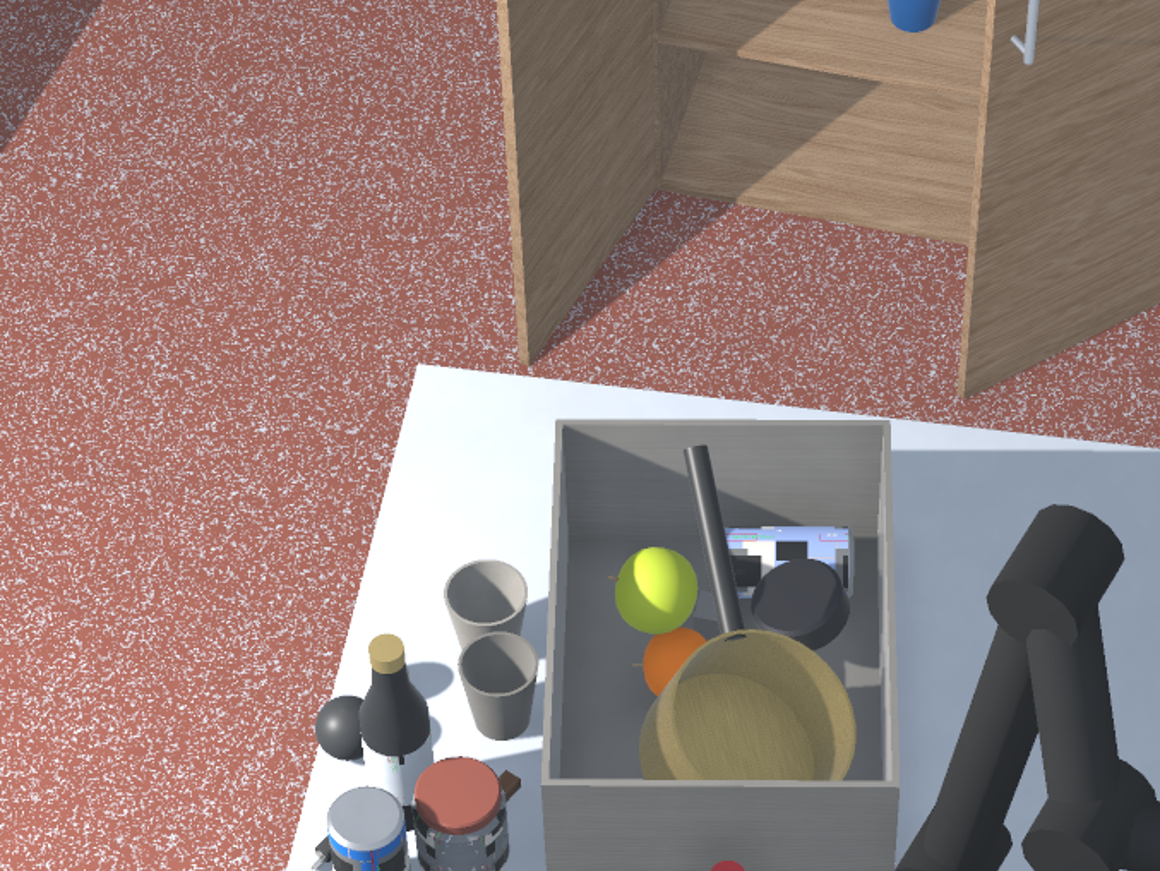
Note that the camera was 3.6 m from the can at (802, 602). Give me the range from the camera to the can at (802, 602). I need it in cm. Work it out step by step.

Depth = 360.0 cm (from the question)
Answer: 360.0 cm
